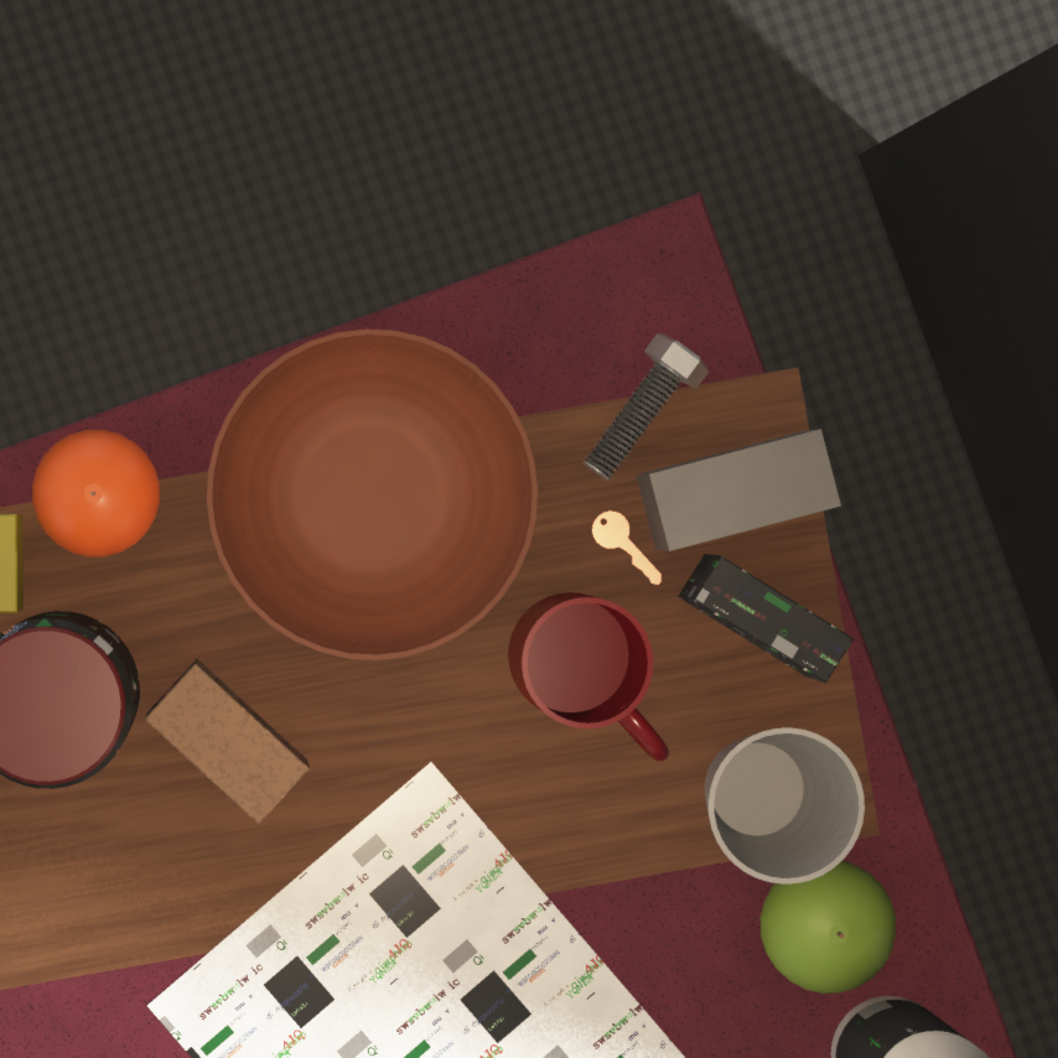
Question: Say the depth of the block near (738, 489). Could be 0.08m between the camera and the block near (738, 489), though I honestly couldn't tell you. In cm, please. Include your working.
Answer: True size ≈ 4.4 cm
Edge pixels: (728, 451), (748, 529)
Size in pixels = √((748 − 728)² + (529 − 451)²) = 81 px
Focal length ≈ 3390 px
Depth = focal length × true size ÷ size in pixels = 3390 × 4.4 ÷ 81 = 184.1 cm
